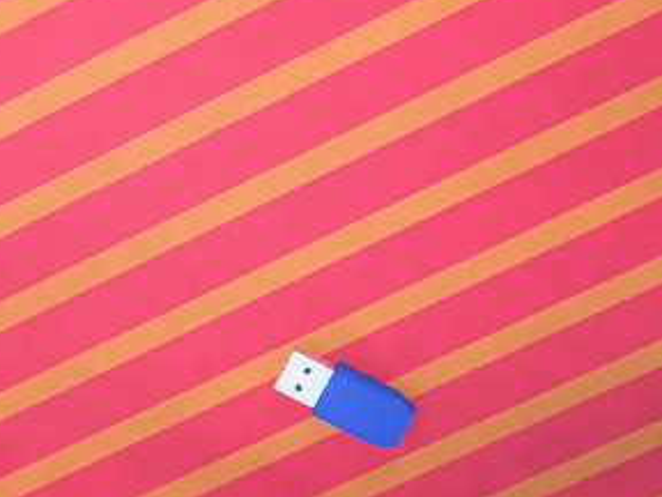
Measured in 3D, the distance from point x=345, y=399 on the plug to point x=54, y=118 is 10.3 centimetres.
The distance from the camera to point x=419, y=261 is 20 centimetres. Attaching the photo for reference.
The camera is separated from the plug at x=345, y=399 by 20 centimetres.
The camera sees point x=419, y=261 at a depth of 20 centimetres.
